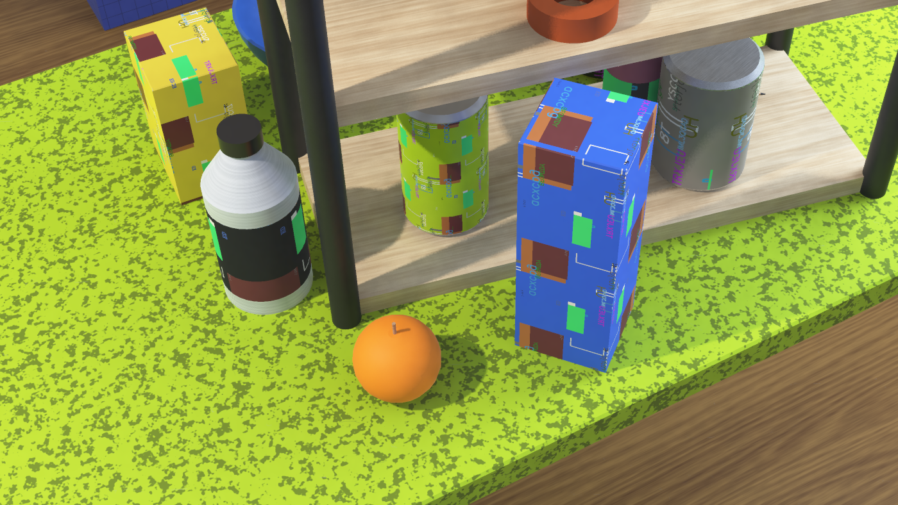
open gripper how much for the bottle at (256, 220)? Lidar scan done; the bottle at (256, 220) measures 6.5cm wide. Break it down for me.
Actual size ≈ 6.5 cm (from the question)
So the width is 6.5 cm.
